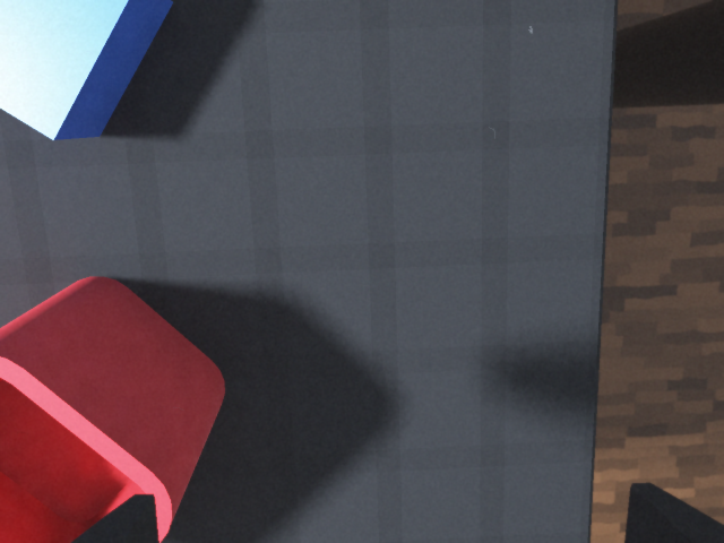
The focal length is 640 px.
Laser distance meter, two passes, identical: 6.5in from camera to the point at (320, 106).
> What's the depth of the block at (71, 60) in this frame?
5.3in
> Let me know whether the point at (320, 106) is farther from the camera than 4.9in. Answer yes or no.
yes
